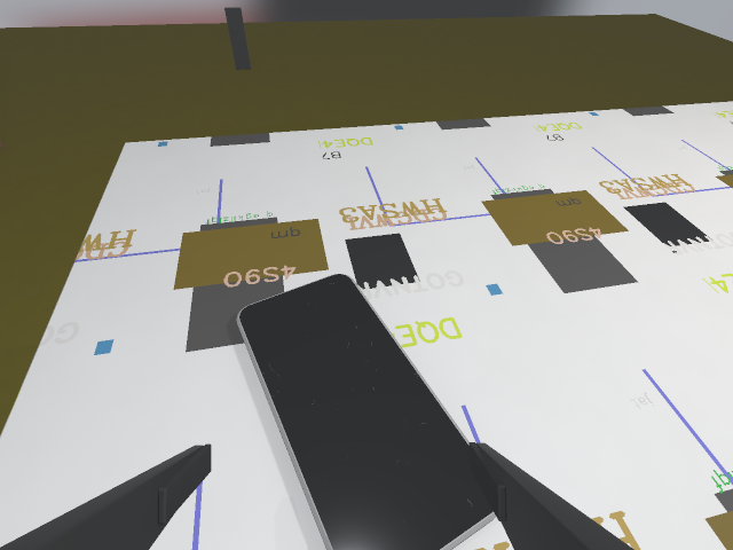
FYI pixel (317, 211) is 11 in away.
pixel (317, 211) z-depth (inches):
11
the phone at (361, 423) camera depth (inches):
6.5
